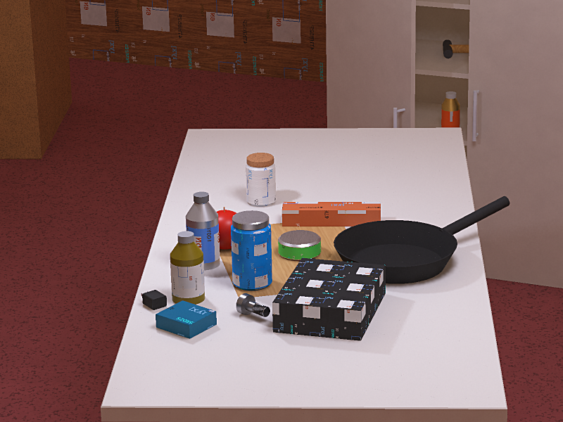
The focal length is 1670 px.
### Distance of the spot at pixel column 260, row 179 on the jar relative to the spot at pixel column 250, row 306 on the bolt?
roughly 0.56 meters

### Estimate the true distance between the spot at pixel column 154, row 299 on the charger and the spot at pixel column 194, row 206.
roughly 0.24 meters

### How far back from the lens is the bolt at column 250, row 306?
roughly 3.04 meters

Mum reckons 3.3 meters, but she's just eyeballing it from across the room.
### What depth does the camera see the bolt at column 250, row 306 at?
roughly 3.04 meters

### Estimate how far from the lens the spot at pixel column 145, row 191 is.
roughly 5.62 meters

